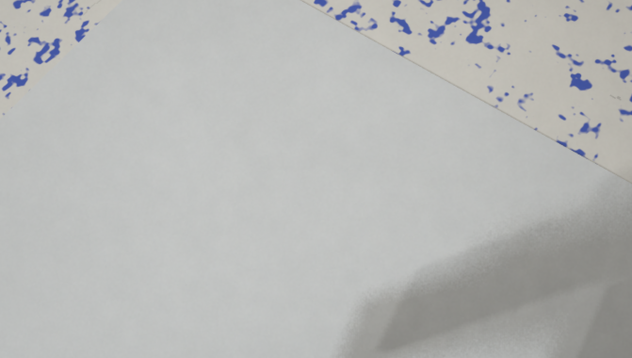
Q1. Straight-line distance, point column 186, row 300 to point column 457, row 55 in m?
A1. 0.148 m

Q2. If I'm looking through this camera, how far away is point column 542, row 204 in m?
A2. 0.201 m

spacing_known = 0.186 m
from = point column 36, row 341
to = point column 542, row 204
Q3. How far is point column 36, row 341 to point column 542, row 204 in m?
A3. 0.186 m

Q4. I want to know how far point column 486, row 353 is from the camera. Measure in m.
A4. 0.176 m

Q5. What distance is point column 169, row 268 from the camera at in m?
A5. 0.2 m

